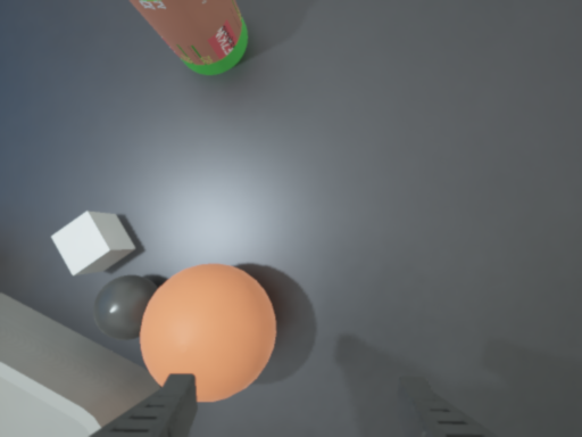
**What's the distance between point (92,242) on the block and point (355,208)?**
166 millimeters

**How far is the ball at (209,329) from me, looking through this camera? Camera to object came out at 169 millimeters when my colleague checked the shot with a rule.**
169 millimeters

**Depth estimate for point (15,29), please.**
273 millimeters

